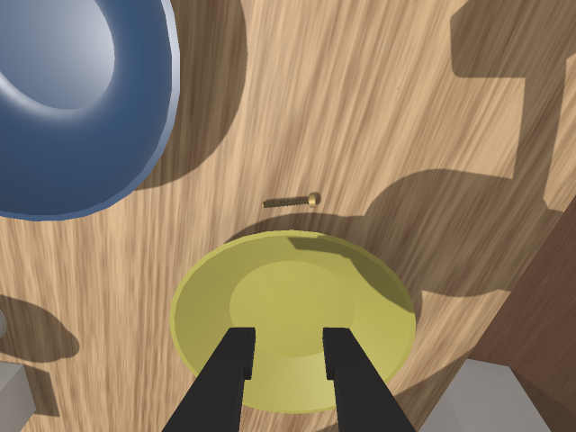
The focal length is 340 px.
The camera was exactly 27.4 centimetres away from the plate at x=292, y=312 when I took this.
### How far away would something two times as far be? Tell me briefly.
That would be 54.8 centimetres.

